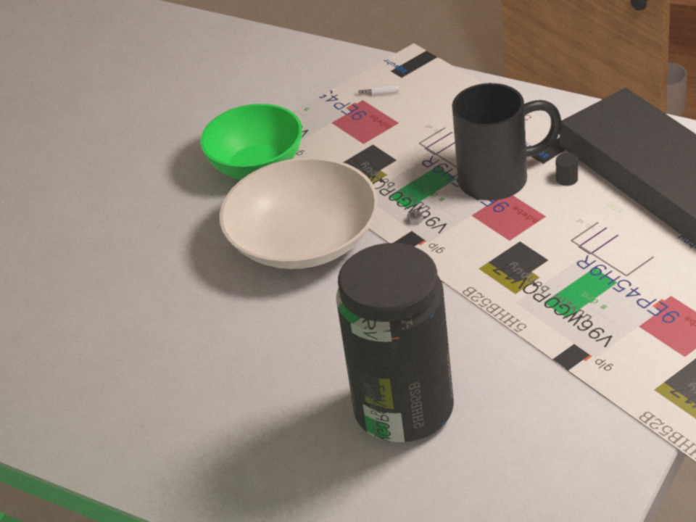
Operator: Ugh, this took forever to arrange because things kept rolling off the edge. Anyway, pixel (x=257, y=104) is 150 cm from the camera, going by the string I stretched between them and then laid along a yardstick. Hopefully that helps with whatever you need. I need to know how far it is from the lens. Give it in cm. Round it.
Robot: 150 cm
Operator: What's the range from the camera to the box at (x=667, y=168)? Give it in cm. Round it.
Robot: 137 cm
